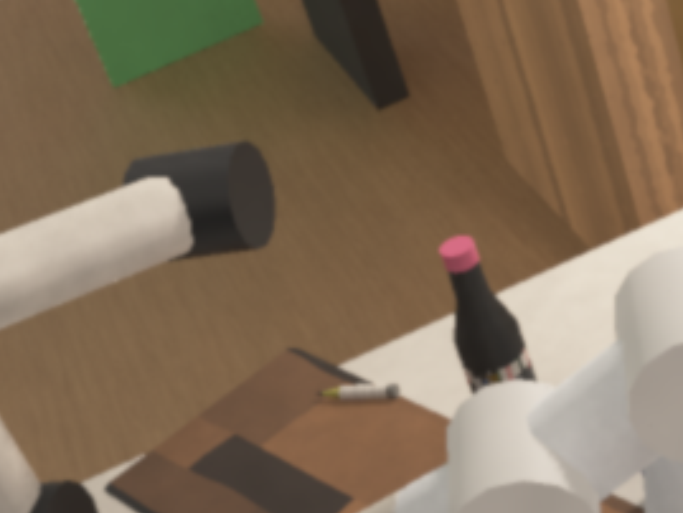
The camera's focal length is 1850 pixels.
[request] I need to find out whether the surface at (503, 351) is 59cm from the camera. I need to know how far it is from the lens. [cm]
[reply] approx. 161cm
